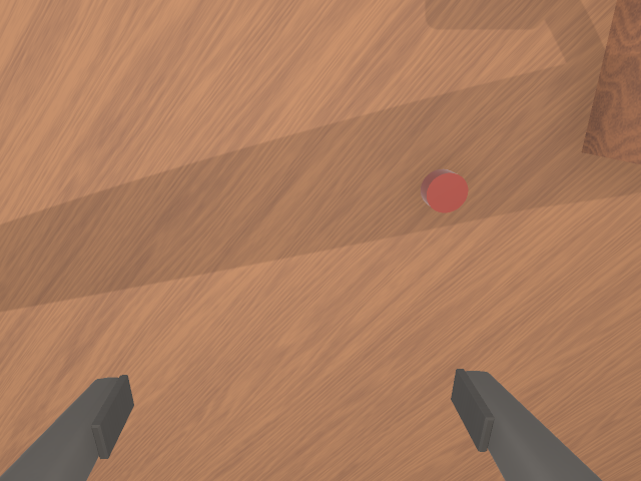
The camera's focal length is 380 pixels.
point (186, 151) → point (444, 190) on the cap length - 18.8 cm
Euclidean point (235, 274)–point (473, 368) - 22.8 cm
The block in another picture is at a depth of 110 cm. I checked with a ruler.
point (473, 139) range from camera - 28.4 cm
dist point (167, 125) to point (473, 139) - 21.9 cm
